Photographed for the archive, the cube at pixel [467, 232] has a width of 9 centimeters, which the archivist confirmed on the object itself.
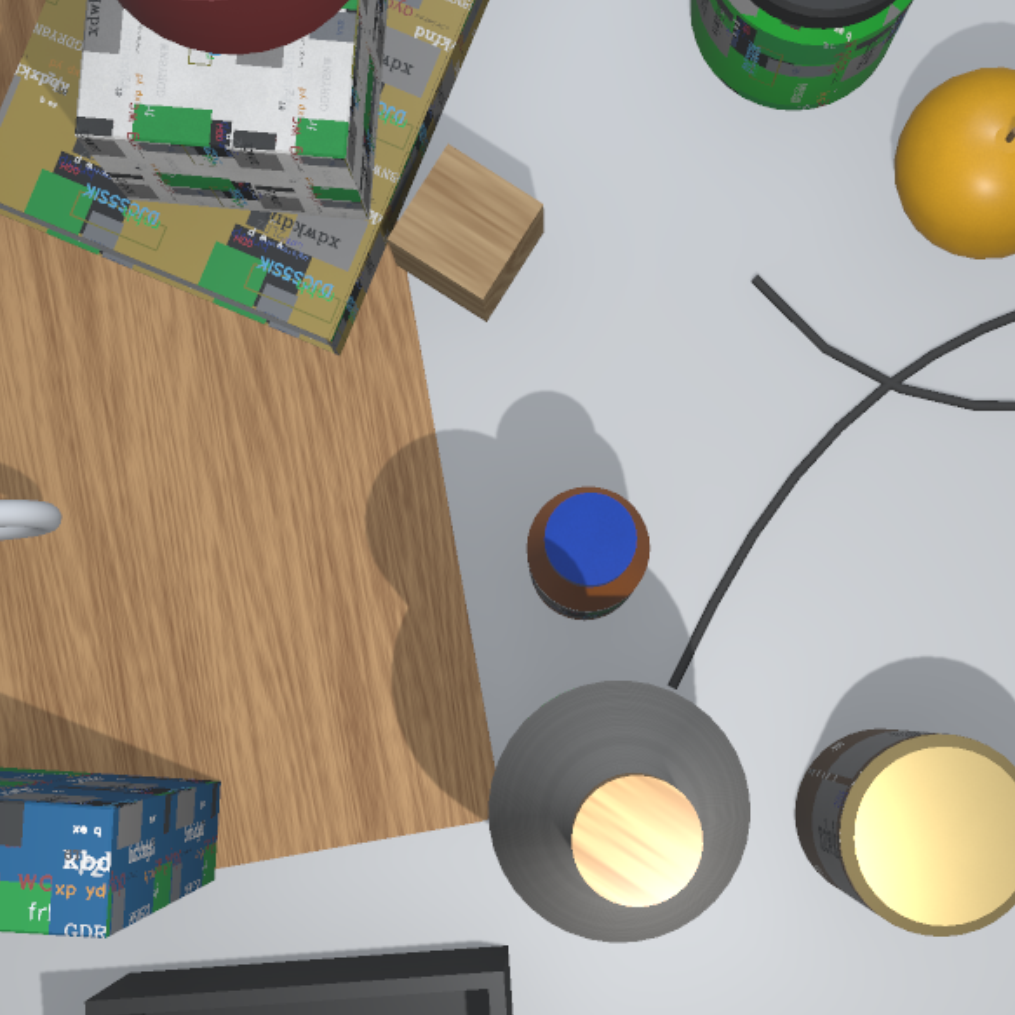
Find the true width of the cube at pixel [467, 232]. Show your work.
Physical size = 9.0 cm (your figure)
No estimate is needed, so the answer is 9.0 cm.
